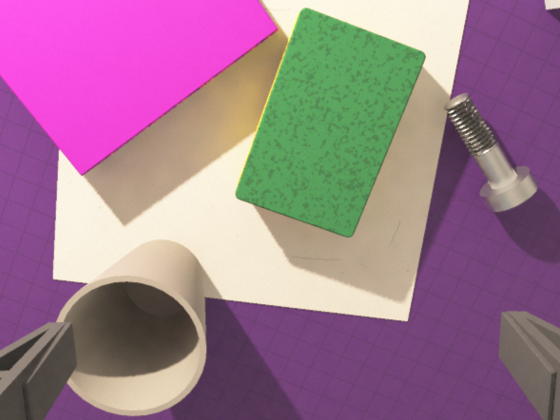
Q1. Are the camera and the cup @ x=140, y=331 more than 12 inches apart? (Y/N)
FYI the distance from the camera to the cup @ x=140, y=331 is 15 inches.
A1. Y

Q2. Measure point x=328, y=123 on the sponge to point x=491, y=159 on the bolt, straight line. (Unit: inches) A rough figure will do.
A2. 4 inches

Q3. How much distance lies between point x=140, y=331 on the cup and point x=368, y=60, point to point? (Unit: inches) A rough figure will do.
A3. 8 inches

